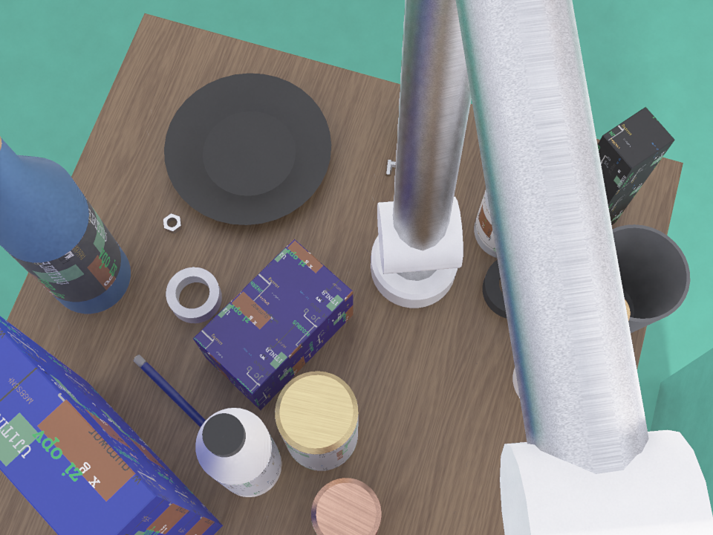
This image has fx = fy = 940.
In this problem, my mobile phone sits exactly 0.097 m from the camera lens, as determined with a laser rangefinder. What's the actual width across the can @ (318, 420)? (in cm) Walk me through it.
Depth ≈ 74.0 cm
Edge pixels: (275, 421), (357, 421)
Apparent size = 357 − 275 = 82 px
True size = depth × apparent size ÷ focal length = 74.0 × 82 ÷ 940 = 6.5 cm
